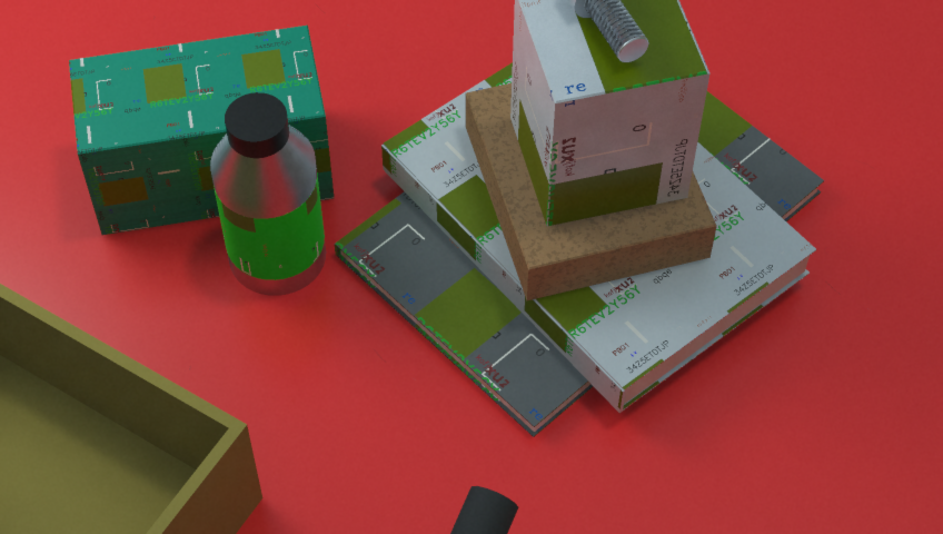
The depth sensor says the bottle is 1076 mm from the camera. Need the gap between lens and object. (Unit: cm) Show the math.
Distance from the camera = 107.6 cm (given)
No estimate is needed, so the answer is 107.6 cm.
